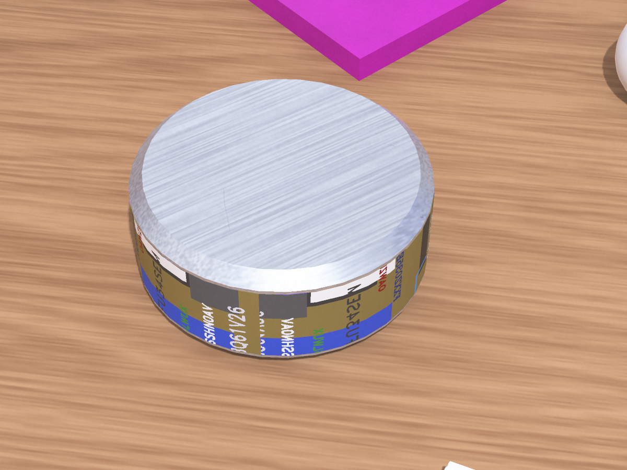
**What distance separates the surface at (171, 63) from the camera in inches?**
About 17.2 inches.

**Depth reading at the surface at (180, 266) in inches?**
It's 12.9 inches away.

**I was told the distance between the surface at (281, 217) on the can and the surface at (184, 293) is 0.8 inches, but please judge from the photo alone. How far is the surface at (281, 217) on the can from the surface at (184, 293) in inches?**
My estimate is 1.3 inches.

